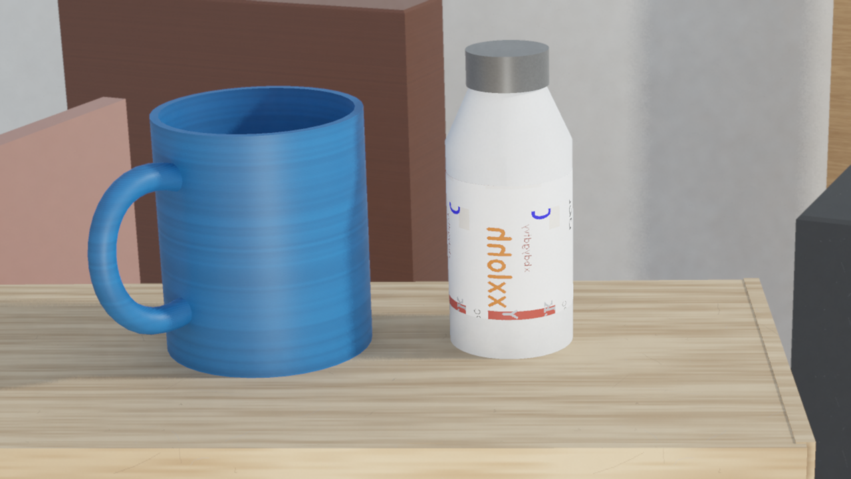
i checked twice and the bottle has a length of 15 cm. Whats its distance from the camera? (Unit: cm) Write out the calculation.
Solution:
Real size ~ 15.0 cm, as given
Edge pixels: (507, 40), (510, 358)
Size in pixels = sqrt((510 - 507)**2 + (358 - 40)**2) = 318 px
Focal length ~ 1820 px
Distance = focal length * real size / size in pixels = 1820 * 15.0 / 318 = 85.8 cm
